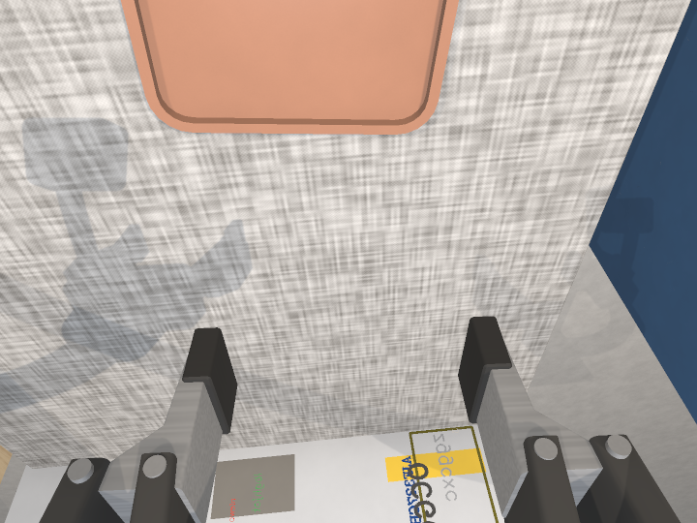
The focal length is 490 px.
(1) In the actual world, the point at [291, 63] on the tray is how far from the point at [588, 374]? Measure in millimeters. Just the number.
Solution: 2137
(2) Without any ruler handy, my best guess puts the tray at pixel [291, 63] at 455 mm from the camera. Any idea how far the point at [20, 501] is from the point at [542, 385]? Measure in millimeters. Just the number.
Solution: 1943
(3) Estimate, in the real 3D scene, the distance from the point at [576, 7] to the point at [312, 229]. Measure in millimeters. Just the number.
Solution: 242
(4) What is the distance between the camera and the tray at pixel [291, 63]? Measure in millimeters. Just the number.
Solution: 308
